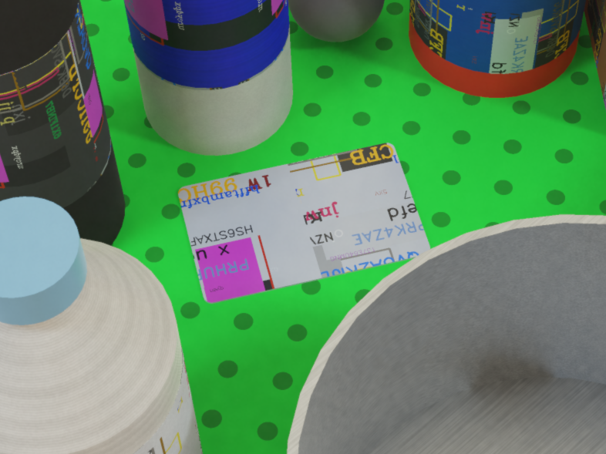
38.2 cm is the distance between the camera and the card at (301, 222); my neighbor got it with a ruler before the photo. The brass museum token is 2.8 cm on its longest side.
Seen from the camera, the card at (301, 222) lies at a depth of 38.2 cm.
